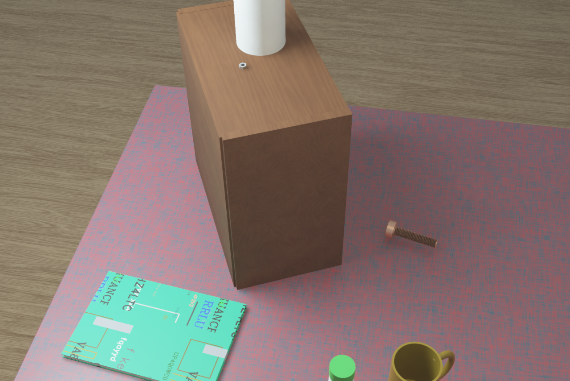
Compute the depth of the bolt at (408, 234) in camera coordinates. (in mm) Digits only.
1269
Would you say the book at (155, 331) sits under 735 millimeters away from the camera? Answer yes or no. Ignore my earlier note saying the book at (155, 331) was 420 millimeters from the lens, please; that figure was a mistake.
No.
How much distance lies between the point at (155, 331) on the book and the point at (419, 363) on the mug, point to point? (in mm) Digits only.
405
